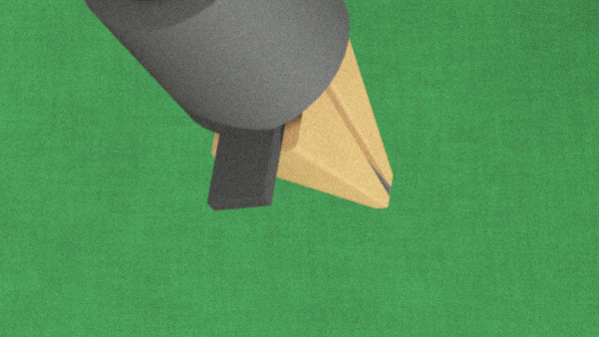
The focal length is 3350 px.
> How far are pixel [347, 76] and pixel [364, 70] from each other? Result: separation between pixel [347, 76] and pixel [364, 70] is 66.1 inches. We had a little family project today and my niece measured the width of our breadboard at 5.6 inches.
66.1 inches
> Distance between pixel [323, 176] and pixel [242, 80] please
3.3 inches
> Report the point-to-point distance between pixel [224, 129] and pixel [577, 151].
68.1 inches
